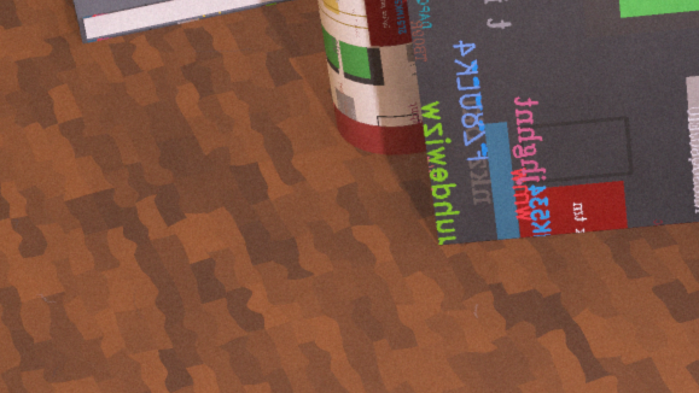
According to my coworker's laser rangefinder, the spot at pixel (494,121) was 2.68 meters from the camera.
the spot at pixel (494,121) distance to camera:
2.68 meters
